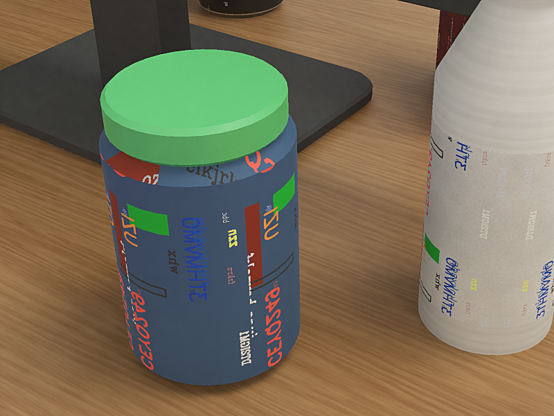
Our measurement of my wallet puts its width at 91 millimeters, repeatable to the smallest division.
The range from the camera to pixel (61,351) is 393 millimeters.
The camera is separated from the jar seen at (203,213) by 320 millimeters.
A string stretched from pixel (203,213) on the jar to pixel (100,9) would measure 263 millimeters.
